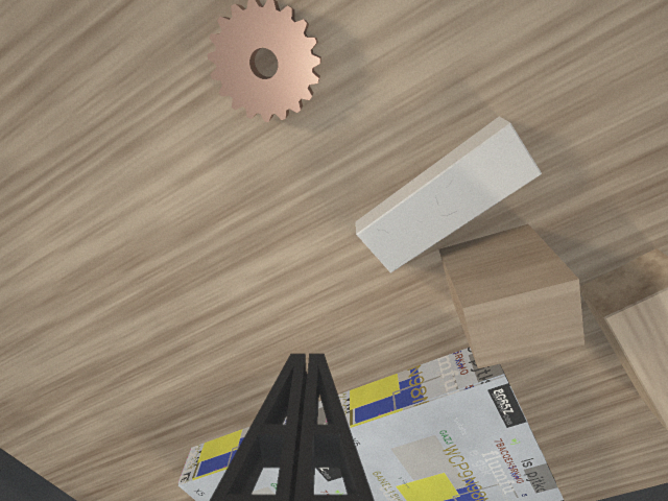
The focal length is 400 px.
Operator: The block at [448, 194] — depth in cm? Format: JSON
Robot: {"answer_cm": 18.5}
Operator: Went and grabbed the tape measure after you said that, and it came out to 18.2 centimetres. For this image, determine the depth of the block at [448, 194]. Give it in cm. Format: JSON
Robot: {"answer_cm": 18.2}
